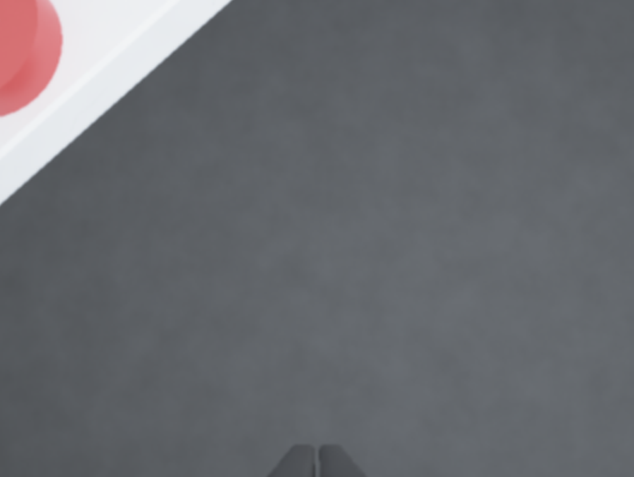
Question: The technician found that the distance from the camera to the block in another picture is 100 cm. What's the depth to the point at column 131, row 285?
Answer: ~85.6 cm.

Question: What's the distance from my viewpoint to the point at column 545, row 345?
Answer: ~81.4 cm.

